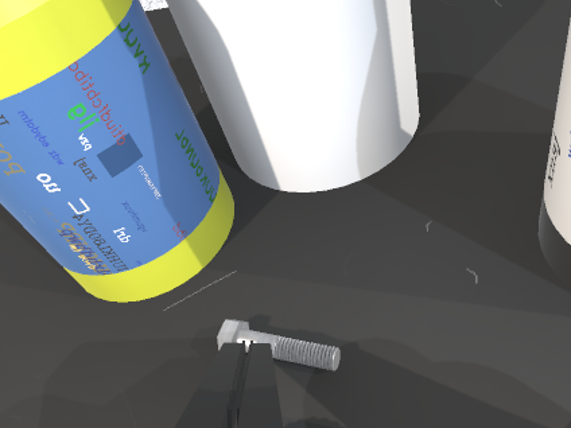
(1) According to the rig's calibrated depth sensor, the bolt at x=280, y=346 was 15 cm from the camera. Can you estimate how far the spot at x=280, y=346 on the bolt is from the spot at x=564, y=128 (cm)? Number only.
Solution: 9.3
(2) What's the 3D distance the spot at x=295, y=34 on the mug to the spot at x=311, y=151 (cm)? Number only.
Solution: 4.5
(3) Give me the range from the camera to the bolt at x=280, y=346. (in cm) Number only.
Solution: 15
